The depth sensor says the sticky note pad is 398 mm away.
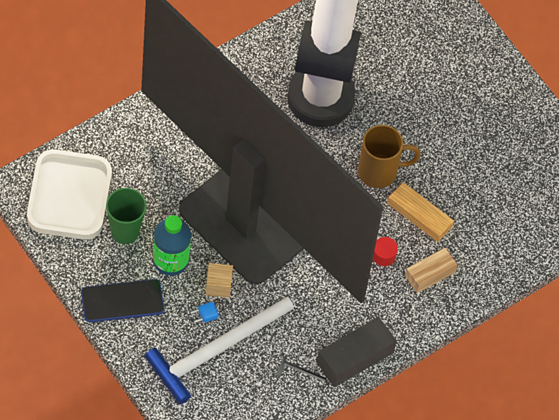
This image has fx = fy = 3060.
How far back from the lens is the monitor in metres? Roughly 5.33 m
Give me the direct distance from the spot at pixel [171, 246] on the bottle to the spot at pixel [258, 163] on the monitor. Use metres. Roughly 0.24 m
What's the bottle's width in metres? Roughly 0.06 m
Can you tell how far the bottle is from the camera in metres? Roughly 5.45 m
